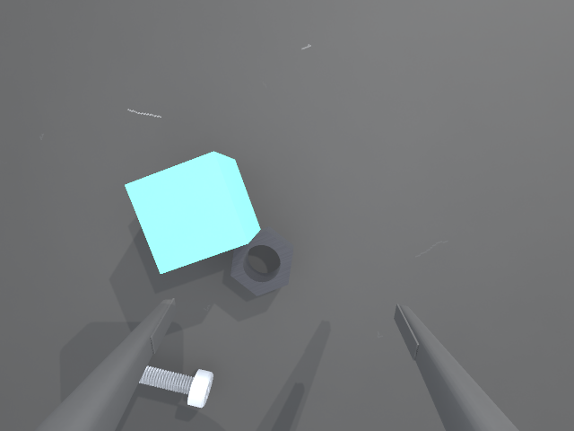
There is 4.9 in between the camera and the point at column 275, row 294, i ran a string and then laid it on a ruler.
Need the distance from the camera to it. The camera is 4.9 in from the point at column 275, row 294.
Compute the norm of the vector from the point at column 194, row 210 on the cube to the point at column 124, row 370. I get 1.8 in.
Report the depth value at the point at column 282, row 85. The depth is 4.6 in.
